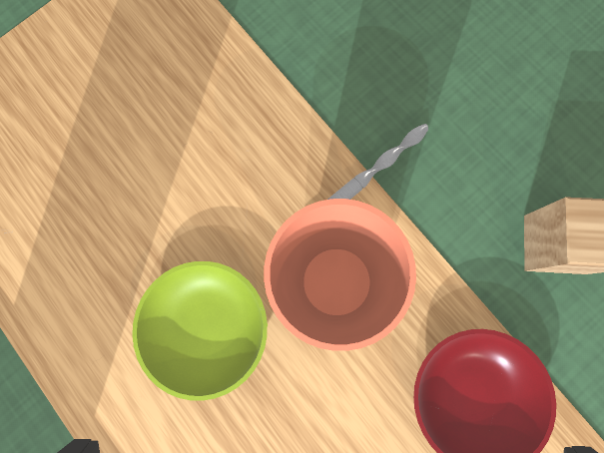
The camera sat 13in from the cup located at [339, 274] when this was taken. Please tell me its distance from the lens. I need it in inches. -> Along the camera's viewing axis, the cup located at [339, 274] is 13in out.
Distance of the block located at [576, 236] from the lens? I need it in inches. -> The block located at [576, 236] is at a depth of 10.6in.
